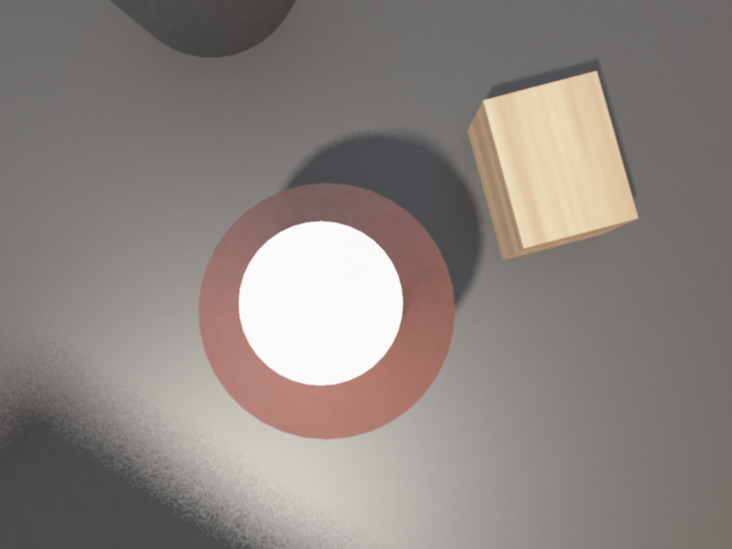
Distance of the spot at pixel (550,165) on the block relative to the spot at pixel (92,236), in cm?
About 14.2 cm.
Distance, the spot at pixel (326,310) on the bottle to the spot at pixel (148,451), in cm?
Just about 15.1 cm.
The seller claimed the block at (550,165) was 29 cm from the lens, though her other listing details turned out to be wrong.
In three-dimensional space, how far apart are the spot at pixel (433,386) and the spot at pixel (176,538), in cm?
I'd say 9.1 cm.
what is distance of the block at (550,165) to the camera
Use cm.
The depth is 28.9 cm.
